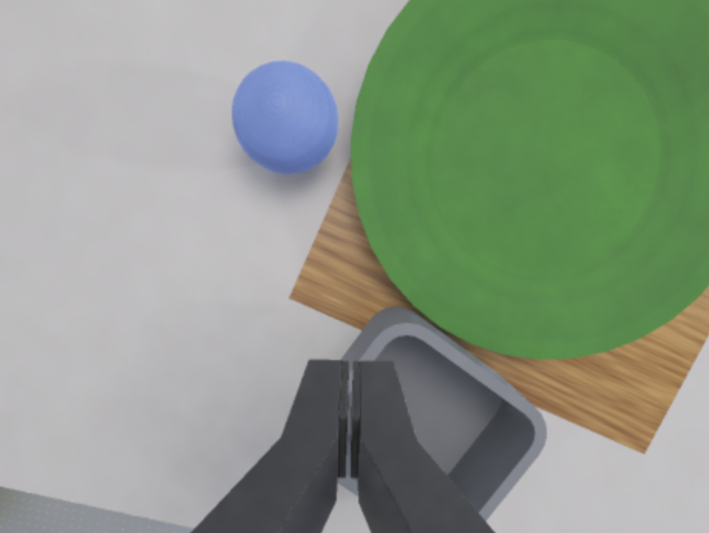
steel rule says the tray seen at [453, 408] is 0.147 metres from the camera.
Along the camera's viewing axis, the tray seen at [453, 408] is 0.147 metres out.
